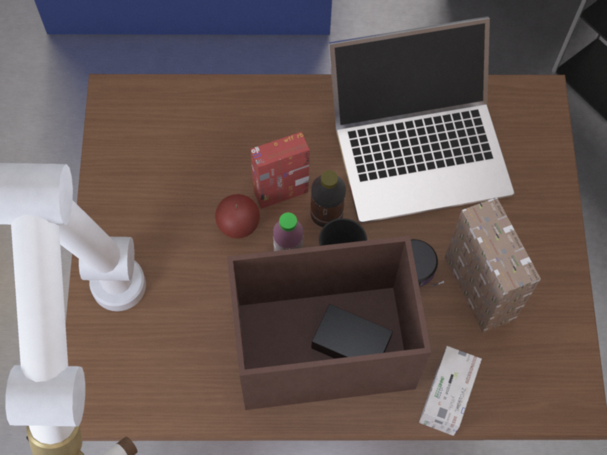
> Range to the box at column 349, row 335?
Roughly 1.79 meters
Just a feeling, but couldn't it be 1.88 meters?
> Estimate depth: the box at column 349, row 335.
Roughly 1.79 meters
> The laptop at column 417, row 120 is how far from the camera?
Roughly 2 meters
